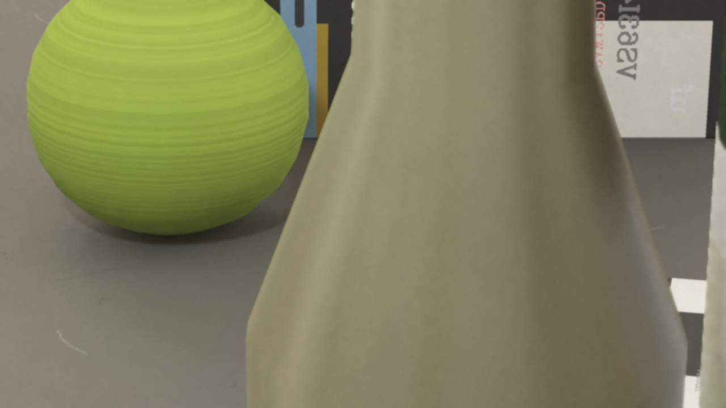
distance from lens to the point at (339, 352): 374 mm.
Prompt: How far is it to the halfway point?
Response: 187 mm.

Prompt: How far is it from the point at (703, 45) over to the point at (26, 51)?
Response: 312 mm.

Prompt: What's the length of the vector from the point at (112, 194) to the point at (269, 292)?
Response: 462 mm.

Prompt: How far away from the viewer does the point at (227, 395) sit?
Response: 762 mm.

